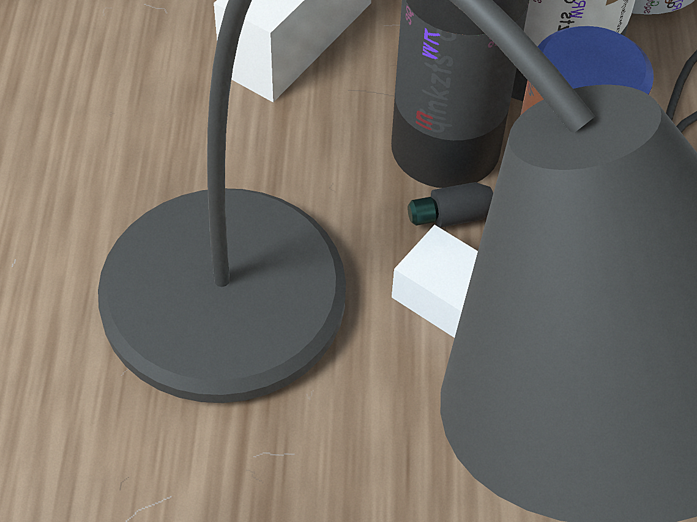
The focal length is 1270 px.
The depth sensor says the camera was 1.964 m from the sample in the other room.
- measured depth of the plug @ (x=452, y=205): 0.652 m
